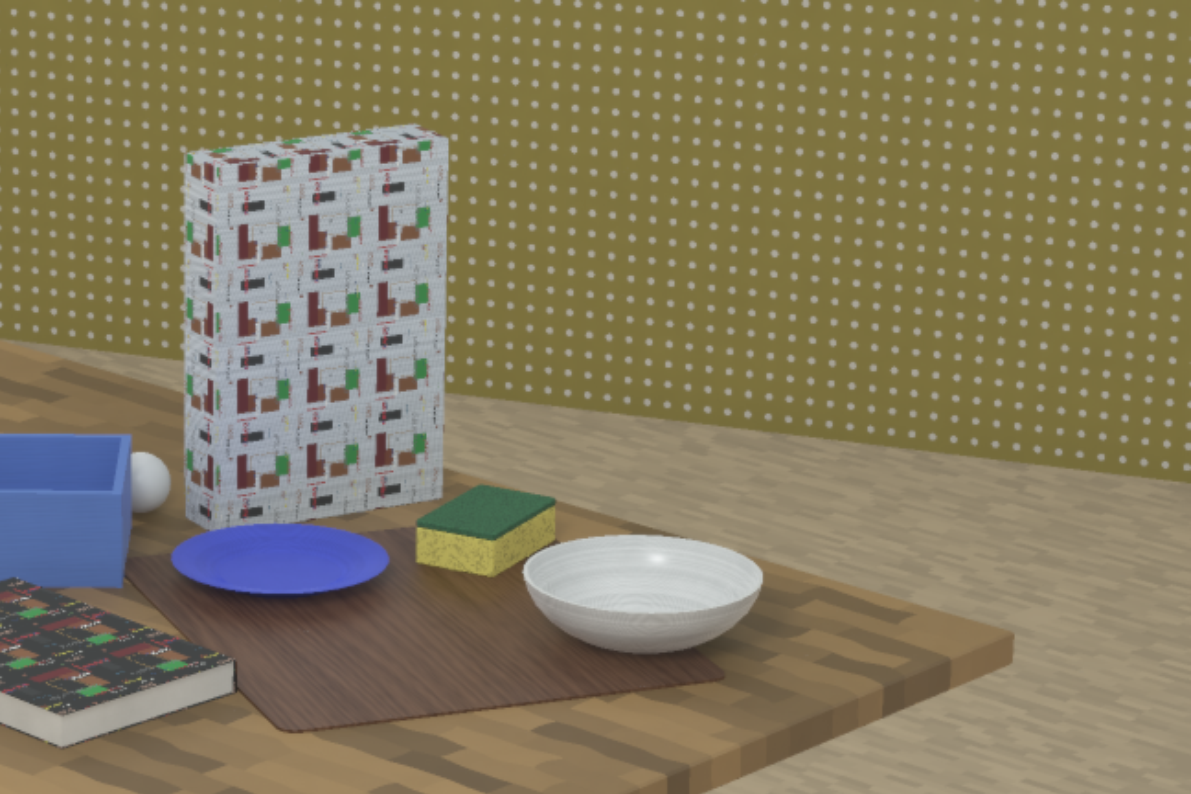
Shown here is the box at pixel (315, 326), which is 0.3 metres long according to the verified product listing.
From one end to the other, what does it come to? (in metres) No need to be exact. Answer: 0.3 metres
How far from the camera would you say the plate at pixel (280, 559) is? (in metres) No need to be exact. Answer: 3.8 metres
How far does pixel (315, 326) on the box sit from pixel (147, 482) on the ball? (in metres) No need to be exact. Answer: 0.2 metres
